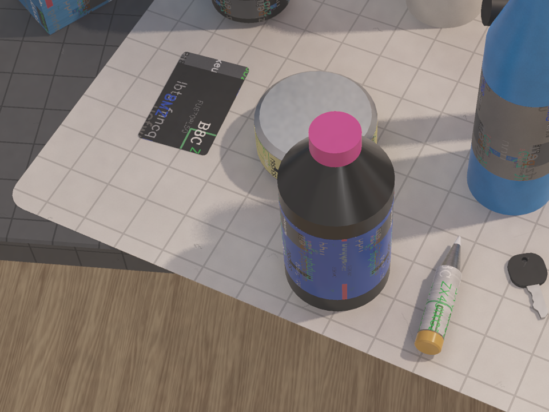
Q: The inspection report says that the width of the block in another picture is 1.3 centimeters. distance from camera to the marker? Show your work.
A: True size ≈ 1.7 cm
Edge pixels: (429, 291), (455, 298)
Size in pixels = √((455 - 429)² + (298 - 291)²) = 27 px
Focal length ≈ 1190 px
Depth = focal length × true size / size in pixels = 1190 × 1.7 / 27 = 74.9 cm
